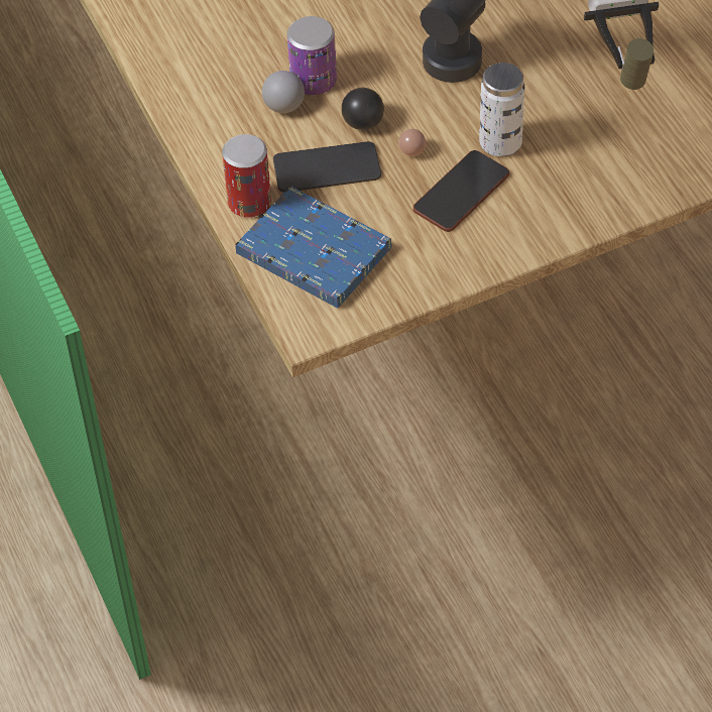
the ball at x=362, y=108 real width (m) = 0.07
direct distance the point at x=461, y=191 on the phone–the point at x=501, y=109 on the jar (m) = 0.14
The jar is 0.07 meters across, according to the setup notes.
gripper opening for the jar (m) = 0.07
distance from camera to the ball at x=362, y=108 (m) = 3.58
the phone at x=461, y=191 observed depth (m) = 3.53
